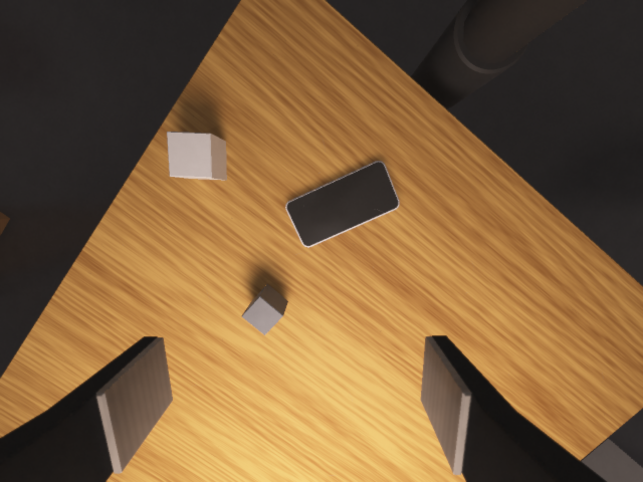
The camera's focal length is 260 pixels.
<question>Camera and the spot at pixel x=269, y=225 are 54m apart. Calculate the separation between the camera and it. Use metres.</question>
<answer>Roughly 0.36m. The 54m figure must have the wrong number or unit.</answer>
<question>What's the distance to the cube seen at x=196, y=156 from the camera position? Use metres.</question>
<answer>0.3m.</answer>
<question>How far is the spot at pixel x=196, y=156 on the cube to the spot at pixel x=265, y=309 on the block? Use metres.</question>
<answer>0.2m.</answer>
